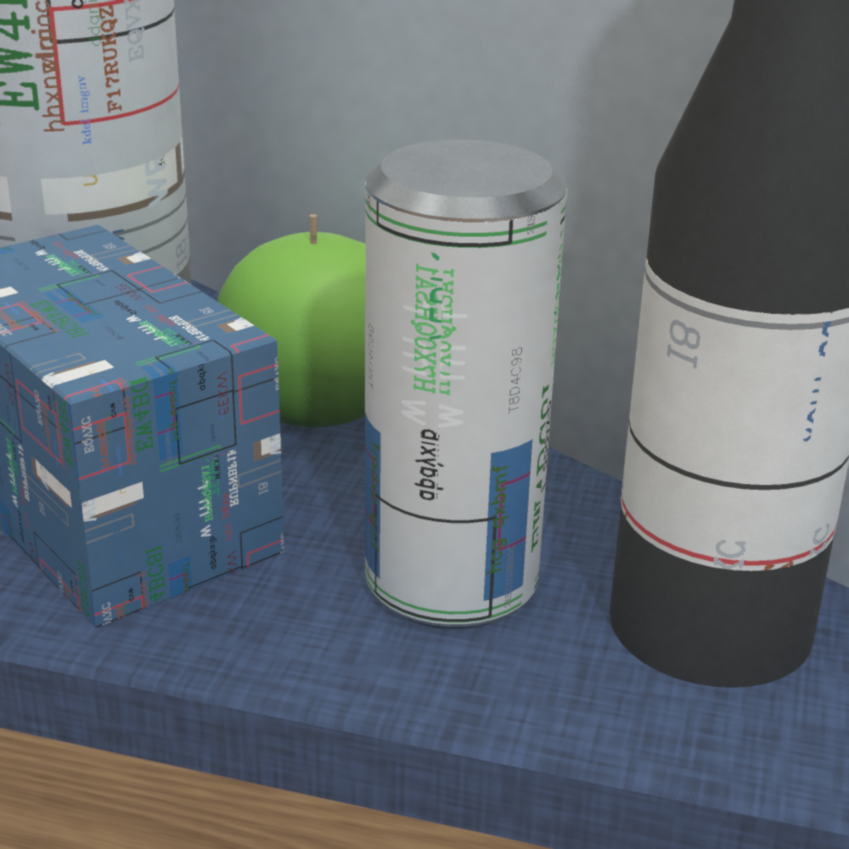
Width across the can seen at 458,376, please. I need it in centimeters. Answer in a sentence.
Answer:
Edge to edge, the can seen at 458,376 spans 5 centimetres.
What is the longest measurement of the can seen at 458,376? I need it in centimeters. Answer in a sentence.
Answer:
The overall length of the can seen at 458,376 works out to 14 centimetres.
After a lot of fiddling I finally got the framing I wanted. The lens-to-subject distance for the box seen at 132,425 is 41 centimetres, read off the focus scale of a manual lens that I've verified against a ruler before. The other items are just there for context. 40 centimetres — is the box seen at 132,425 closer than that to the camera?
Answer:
no
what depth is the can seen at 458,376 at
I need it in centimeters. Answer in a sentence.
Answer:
The distance from the camera to the can seen at 458,376 is 39 centimetres.
